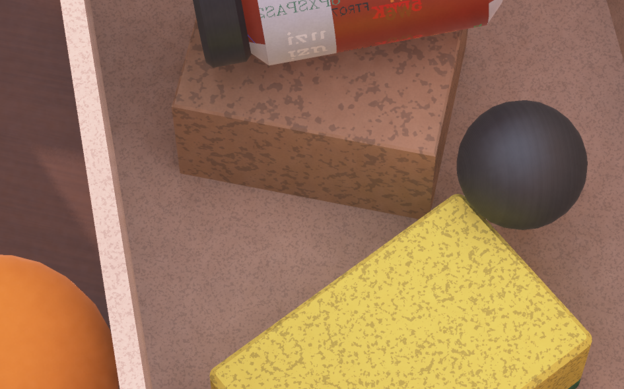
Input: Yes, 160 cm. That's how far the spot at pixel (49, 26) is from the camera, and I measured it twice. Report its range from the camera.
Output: 160 cm.
